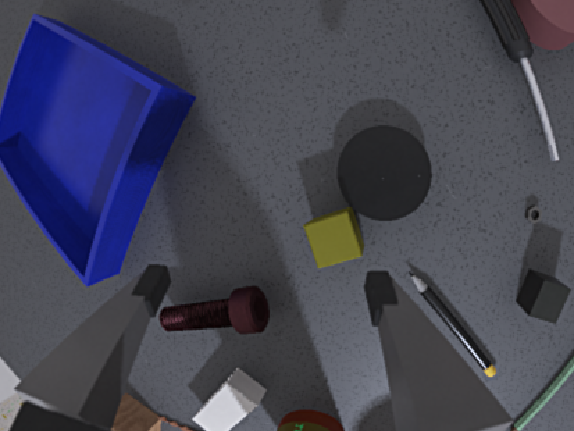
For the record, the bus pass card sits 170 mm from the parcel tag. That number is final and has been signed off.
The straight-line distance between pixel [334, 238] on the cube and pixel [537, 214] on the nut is 127 mm.
